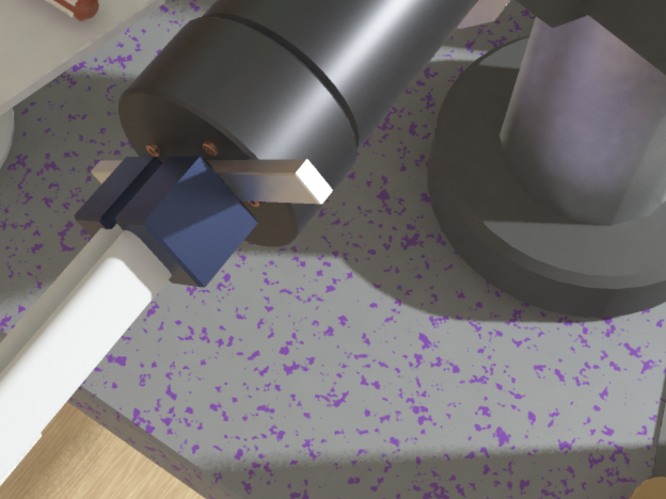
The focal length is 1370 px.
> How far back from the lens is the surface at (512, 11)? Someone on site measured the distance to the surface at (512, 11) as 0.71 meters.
Using the given value, 0.71 meters.
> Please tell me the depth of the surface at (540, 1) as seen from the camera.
The camera is 0.459 meters from the surface at (540, 1).
